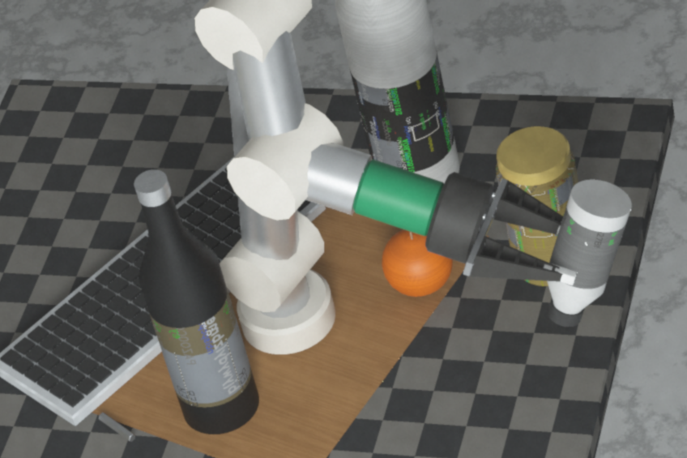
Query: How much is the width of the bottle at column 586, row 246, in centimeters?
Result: about 5cm
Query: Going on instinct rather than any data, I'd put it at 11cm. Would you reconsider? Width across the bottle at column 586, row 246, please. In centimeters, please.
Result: about 5cm
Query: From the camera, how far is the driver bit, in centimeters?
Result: about 261cm
